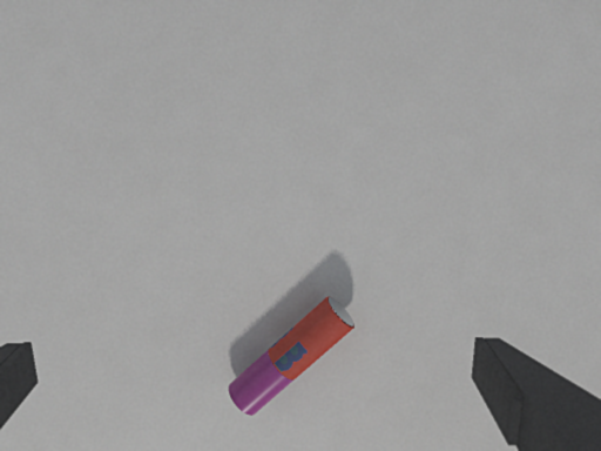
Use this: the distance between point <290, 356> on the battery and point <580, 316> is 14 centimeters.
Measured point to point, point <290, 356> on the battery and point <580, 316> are 14 centimeters apart.
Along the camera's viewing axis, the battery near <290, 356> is 24 centimeters out.
